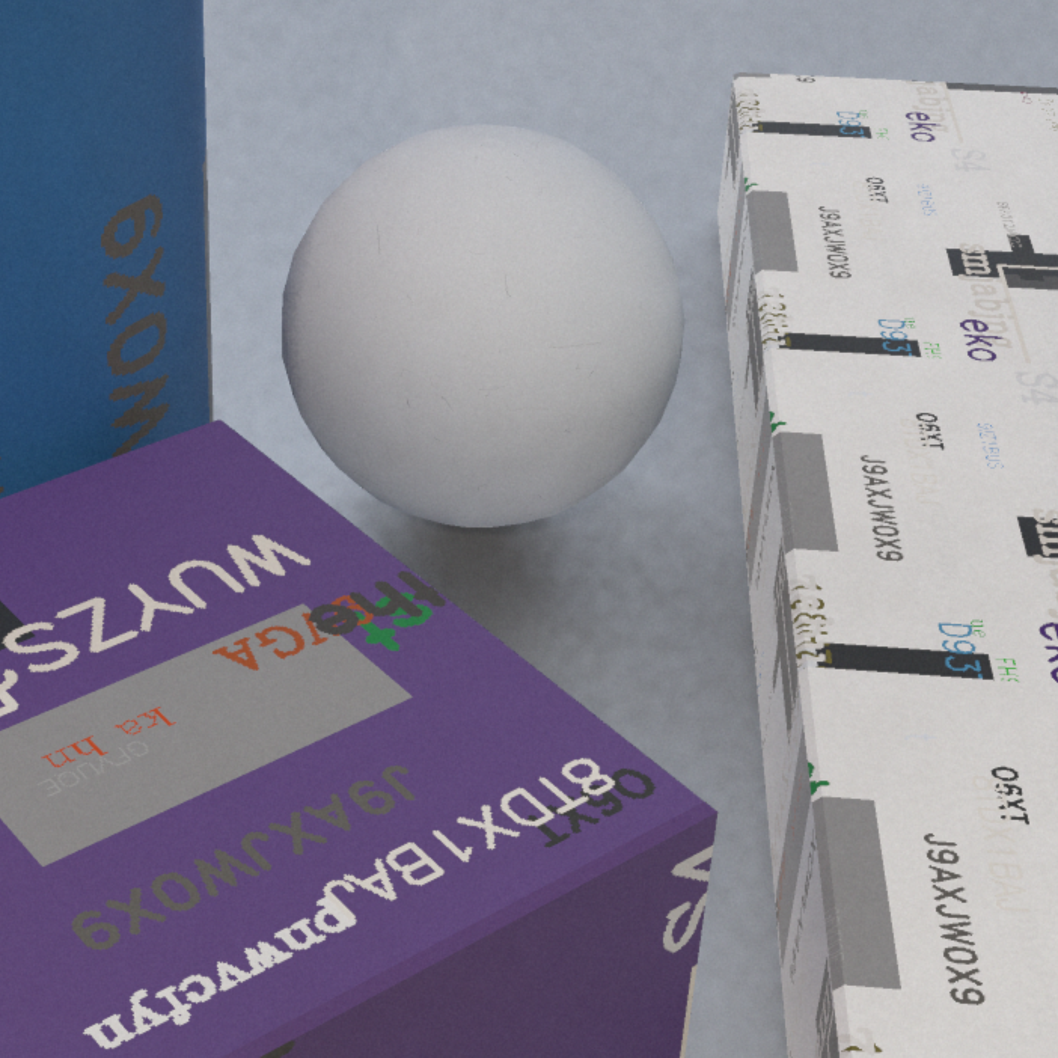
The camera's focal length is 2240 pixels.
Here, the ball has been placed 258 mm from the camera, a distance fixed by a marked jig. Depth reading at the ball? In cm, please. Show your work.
Distance = 25.8 cm (from the question)
Answer: 25.8 cm
